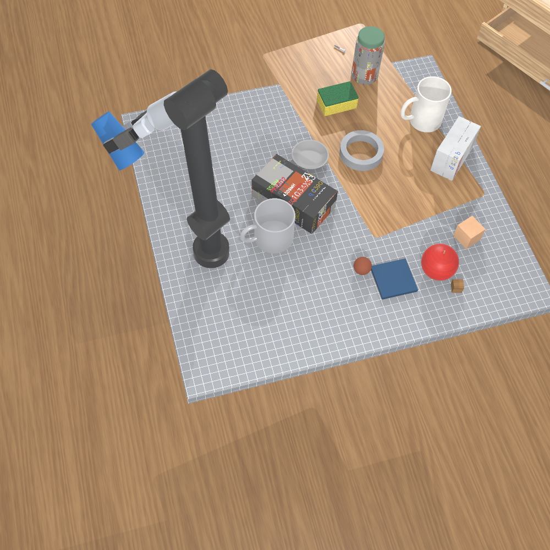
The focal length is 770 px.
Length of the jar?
roughly 14 centimetres
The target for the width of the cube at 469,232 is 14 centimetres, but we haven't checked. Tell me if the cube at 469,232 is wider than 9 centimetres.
no
